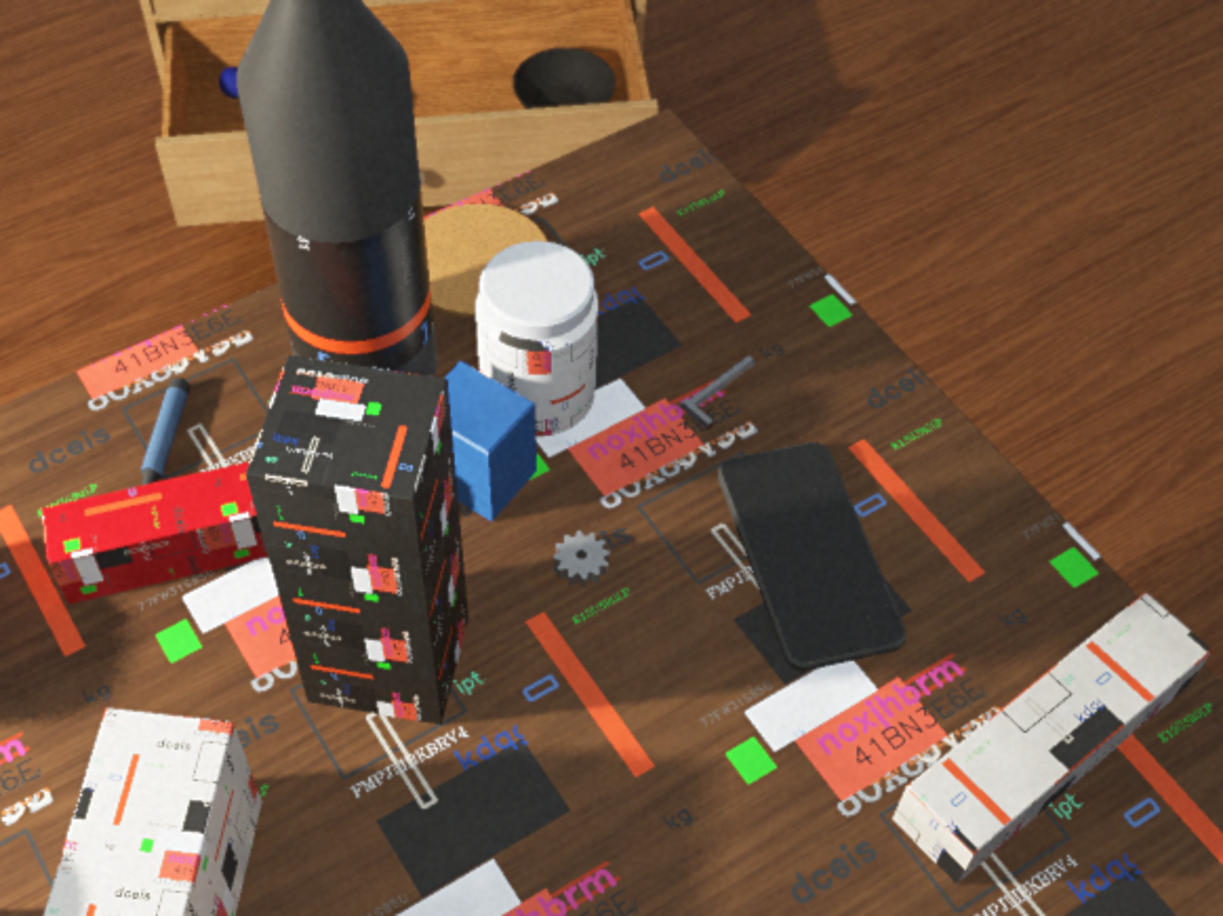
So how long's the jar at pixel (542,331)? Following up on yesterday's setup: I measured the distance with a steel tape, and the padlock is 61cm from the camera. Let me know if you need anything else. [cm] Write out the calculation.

Depth: about 94.8 cm
Edge pixels: (536, 243), (536, 434)
Span in the image = 434 - 243 = 191 px
Focal length: about 1630 px
Real span = depth * span in the image / focal length = 94.8 * 191 / 1630 = 11.1 cm
